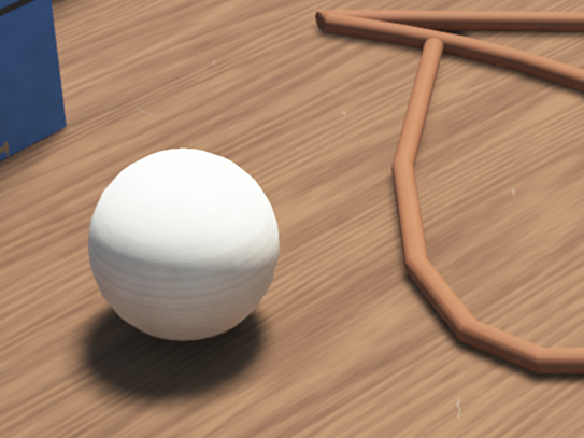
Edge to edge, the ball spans 3.9cm.
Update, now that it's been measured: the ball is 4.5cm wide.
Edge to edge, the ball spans 4.5cm.
